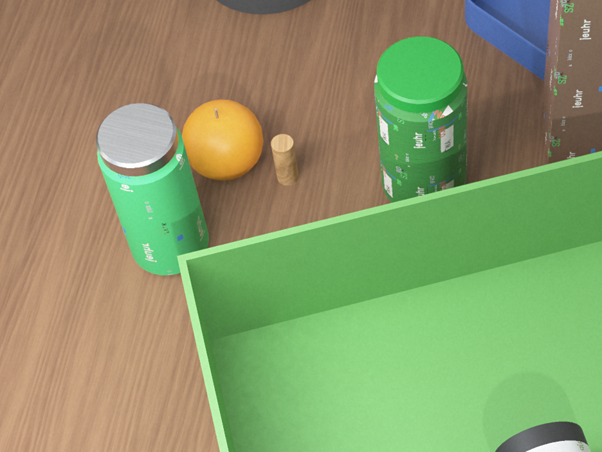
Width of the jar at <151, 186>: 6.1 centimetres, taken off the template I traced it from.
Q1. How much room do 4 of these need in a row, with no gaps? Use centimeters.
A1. That comes to 24.4 cm.

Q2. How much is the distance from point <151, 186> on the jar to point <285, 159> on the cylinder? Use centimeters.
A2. Straight line: 15 cm.

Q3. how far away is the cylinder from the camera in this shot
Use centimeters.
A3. That's 113.5 cm.

